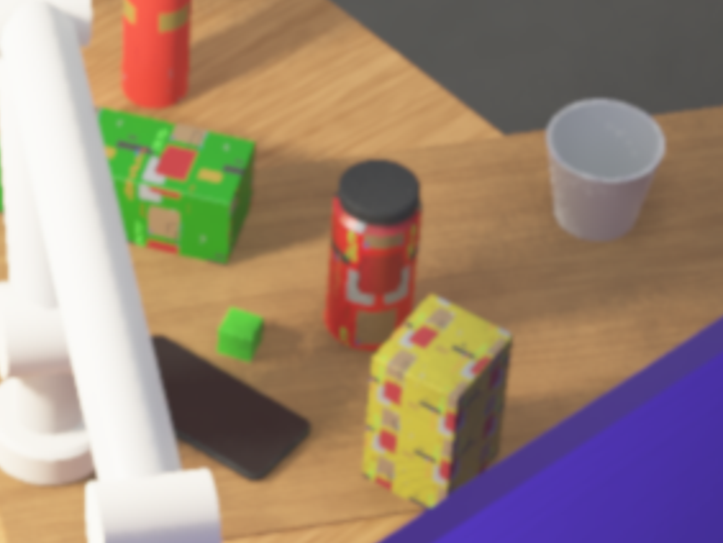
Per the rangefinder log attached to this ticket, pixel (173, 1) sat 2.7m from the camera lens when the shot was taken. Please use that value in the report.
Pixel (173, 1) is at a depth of 2.7m.
